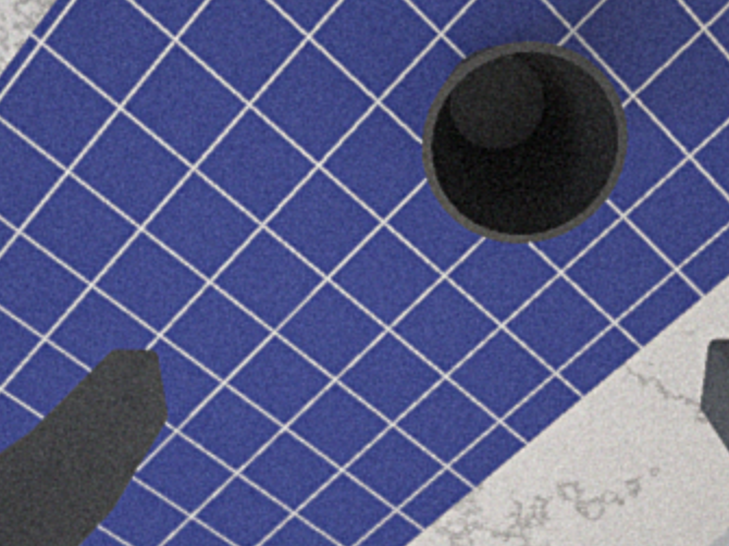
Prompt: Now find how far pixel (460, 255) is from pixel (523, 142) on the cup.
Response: ~6cm

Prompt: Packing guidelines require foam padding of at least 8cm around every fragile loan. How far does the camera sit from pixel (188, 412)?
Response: ~37cm

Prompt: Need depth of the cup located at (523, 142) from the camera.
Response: ~29cm

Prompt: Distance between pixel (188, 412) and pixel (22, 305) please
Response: ~9cm

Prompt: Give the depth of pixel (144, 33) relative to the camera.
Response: ~29cm

